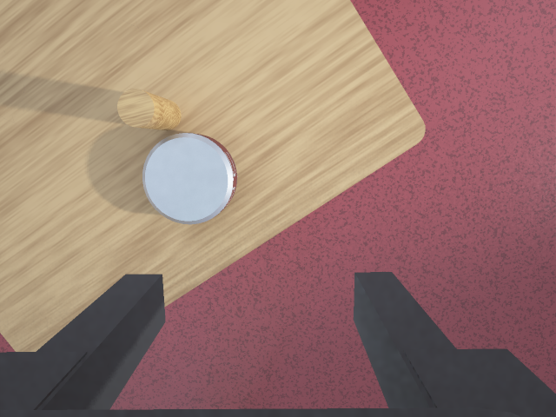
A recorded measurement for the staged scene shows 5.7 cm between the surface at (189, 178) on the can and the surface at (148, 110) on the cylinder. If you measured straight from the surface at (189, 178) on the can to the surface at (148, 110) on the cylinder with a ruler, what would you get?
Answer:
5.7 cm
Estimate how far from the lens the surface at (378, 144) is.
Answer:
29.6 cm
